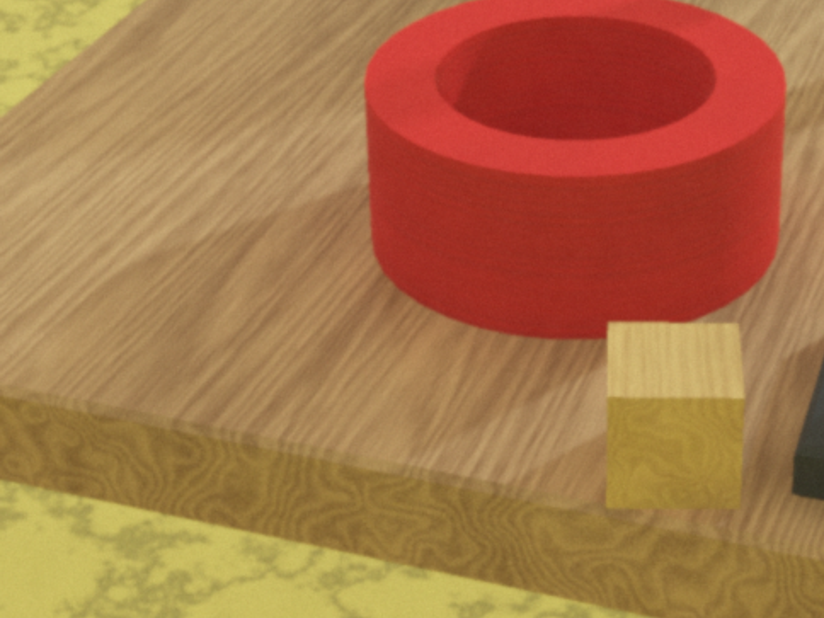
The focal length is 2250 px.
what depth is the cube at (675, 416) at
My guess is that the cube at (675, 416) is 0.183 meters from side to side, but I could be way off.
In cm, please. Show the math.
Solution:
Real span ≈ 3.0 cm
Opposite edges: (609, 415), (743, 417)
Span in pixels = √((743 - 609)² + (417 - 415)²) = 134 px
Depth = focal length · real span / span in pixels = 2250 · 3.0 / 134 = 50.4 cm
